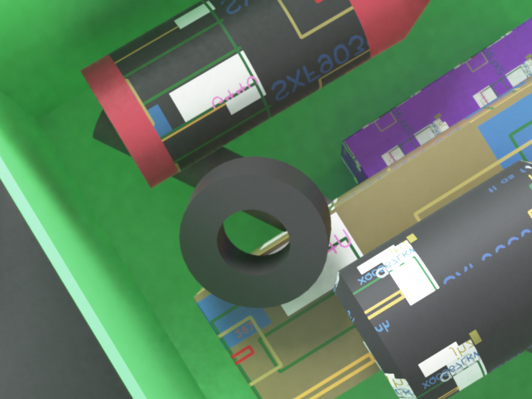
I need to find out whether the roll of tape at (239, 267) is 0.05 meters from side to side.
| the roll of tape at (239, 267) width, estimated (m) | 0.06 |
